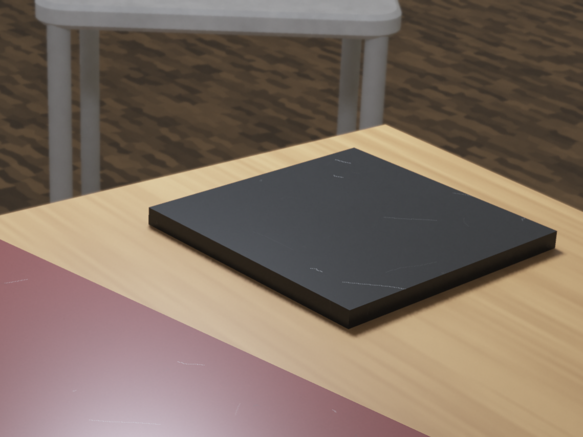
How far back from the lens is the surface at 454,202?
48.1 centimetres
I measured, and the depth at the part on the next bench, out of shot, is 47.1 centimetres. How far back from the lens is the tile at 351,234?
45.5 centimetres
